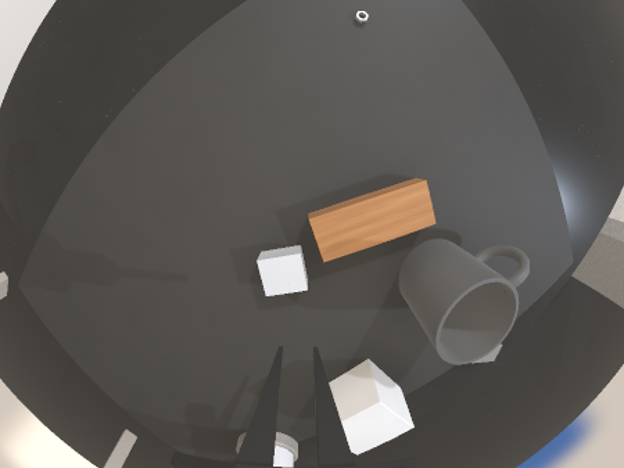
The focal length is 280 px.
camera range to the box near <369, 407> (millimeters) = 212
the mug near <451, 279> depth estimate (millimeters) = 171
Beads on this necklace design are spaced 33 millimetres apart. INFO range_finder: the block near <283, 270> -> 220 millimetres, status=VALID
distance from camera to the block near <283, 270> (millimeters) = 220
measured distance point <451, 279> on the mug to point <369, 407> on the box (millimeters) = 141
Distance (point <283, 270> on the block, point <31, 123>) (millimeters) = 363
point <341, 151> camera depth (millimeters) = 217
